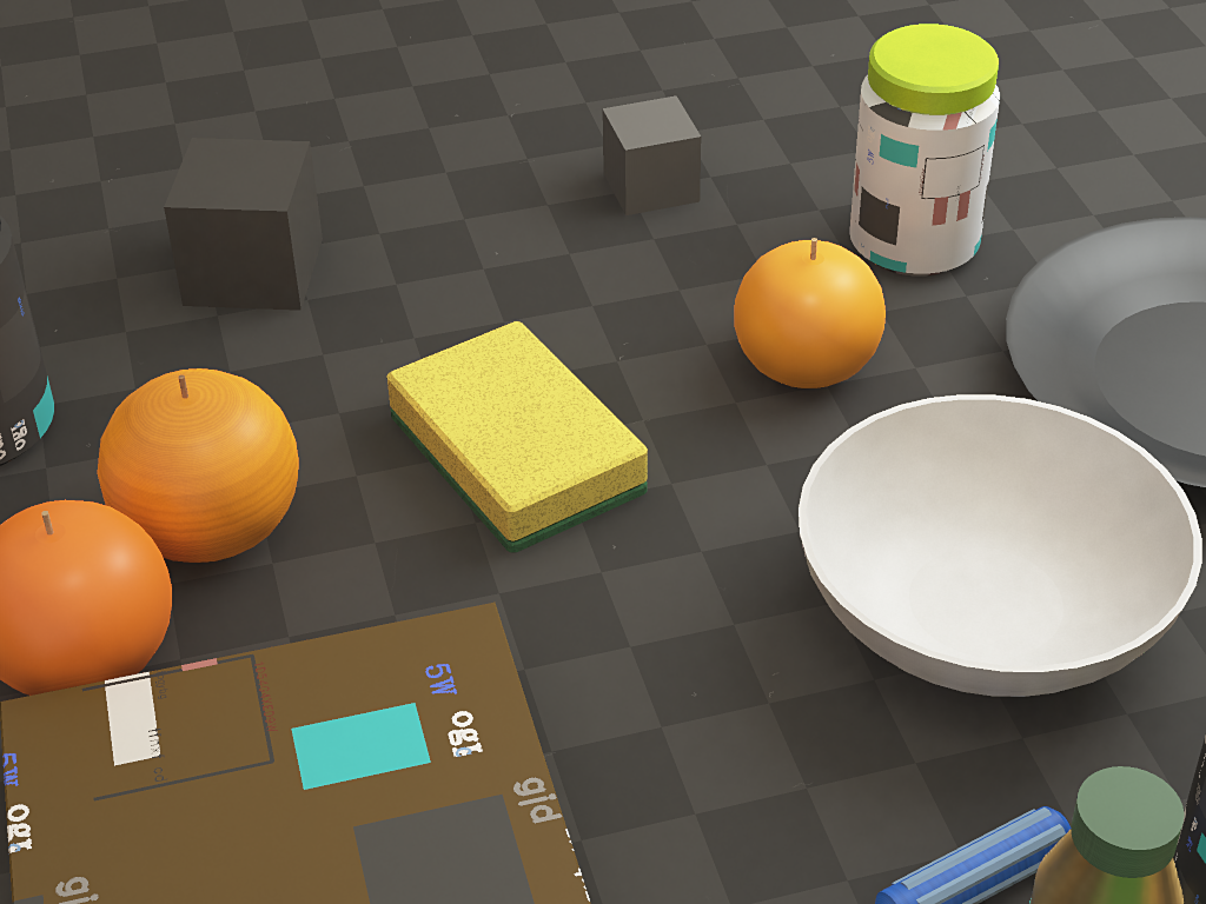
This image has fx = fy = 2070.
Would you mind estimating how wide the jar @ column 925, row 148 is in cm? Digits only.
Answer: 6.2
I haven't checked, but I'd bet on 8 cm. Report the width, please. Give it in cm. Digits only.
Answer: 6.2
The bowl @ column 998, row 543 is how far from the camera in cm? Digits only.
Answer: 85.5
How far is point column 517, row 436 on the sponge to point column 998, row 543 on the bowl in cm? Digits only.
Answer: 20.5
